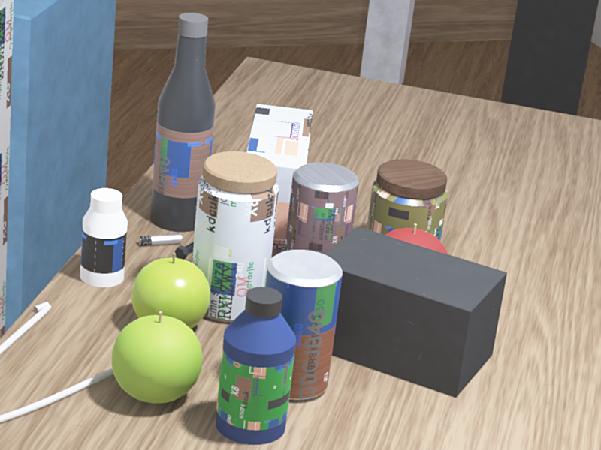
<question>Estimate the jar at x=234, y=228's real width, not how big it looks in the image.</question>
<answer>7 centimeters.</answer>
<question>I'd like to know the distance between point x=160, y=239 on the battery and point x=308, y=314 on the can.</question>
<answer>33 centimeters.</answer>
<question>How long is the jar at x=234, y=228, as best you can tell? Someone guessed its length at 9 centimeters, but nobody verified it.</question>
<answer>16 centimeters.</answer>
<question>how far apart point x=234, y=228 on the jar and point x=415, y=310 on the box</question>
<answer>19 centimeters.</answer>
